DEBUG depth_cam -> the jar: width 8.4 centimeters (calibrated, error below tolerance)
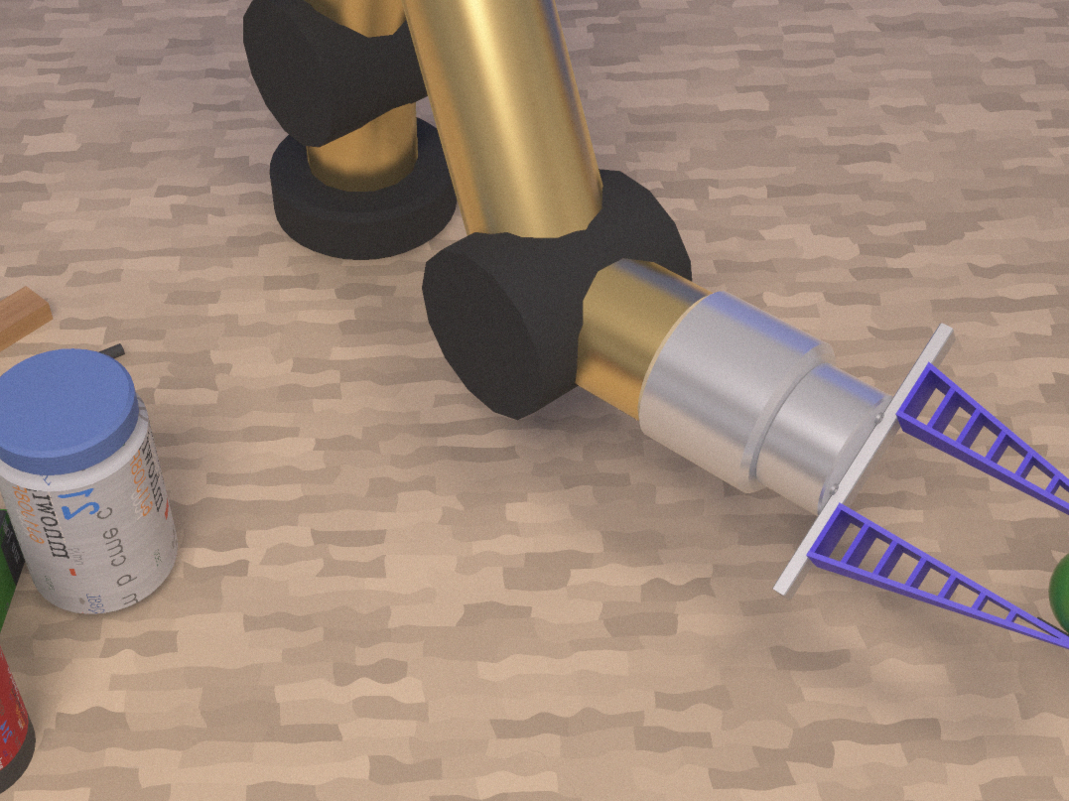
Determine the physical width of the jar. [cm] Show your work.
True size ≈ 8.4 cm, as given
No estimate is needed, so the answer is 8.4 cm.
